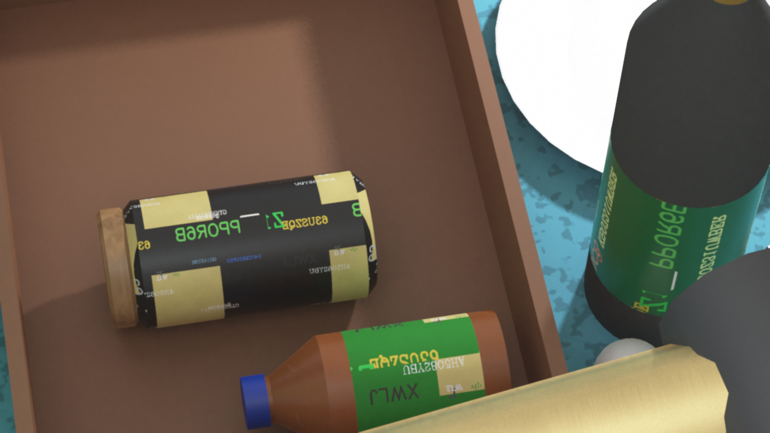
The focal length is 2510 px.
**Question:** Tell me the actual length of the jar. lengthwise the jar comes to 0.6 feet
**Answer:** 0.6 feet

